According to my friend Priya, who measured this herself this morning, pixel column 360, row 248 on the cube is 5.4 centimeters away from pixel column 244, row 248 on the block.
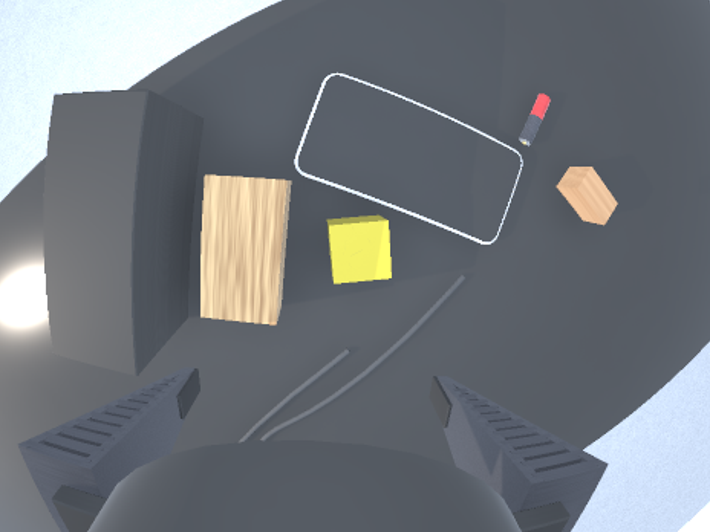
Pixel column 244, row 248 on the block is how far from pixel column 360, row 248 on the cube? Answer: It's 5.4 centimeters.
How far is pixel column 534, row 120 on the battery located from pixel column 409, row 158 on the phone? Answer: 8.2 centimeters
